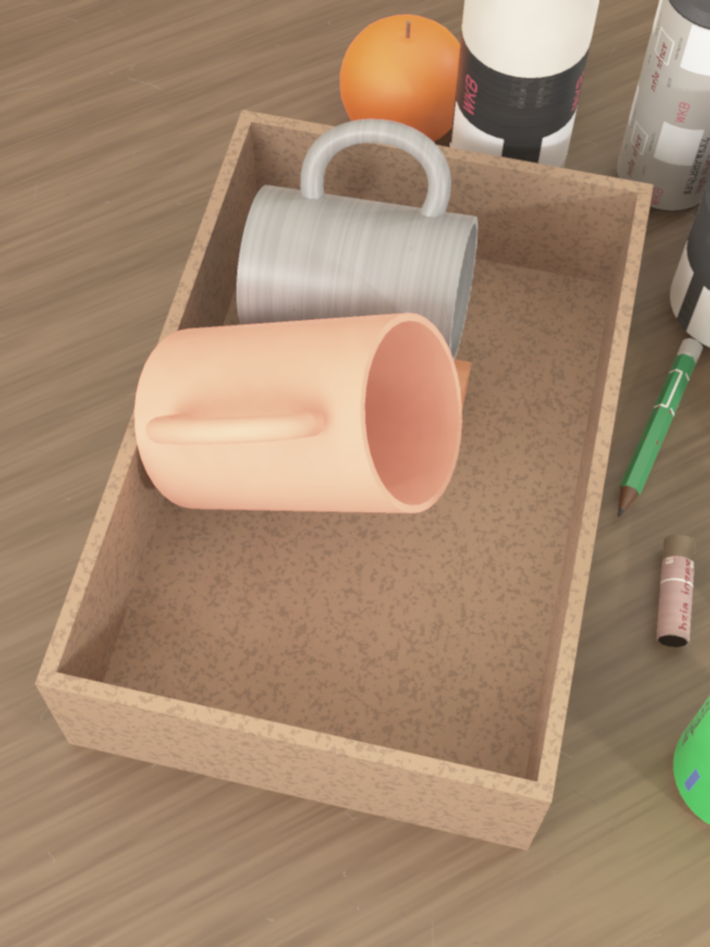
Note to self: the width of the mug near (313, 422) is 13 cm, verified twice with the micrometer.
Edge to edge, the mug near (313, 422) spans 13 cm.
